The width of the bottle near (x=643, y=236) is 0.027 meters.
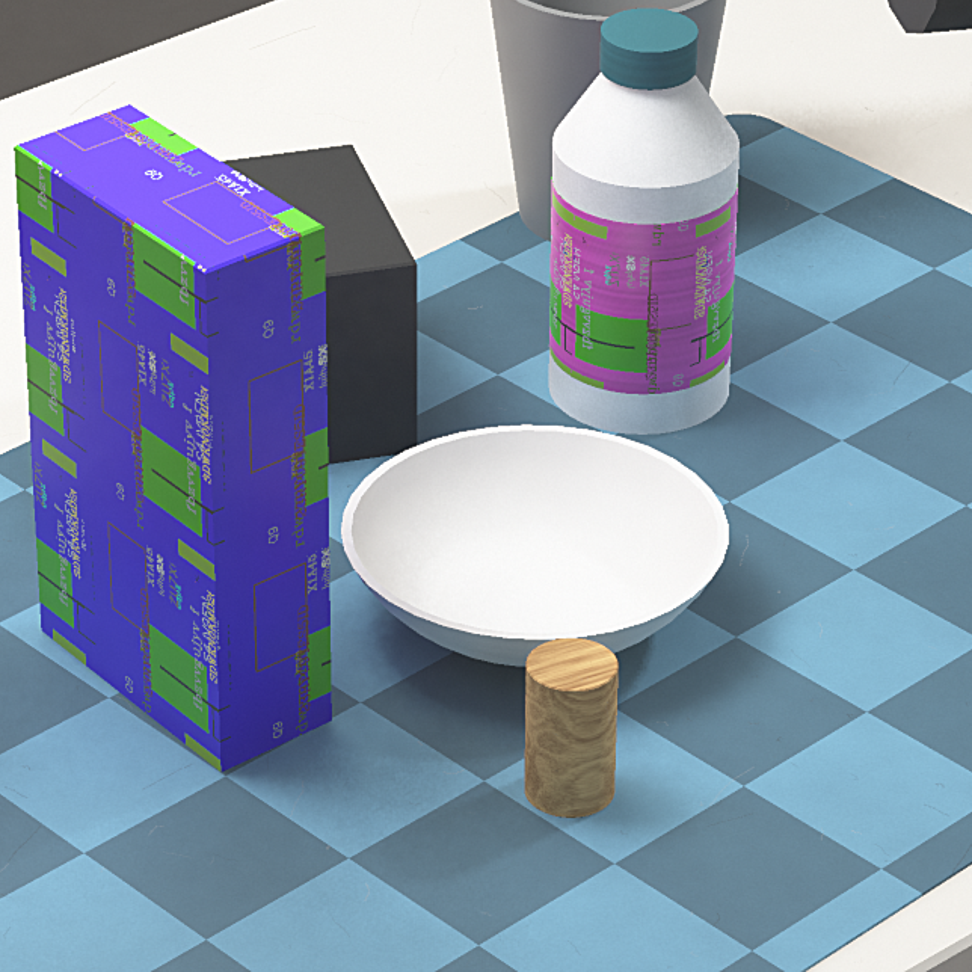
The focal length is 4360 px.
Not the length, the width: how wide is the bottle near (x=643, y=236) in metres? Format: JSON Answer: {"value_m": 0.027}
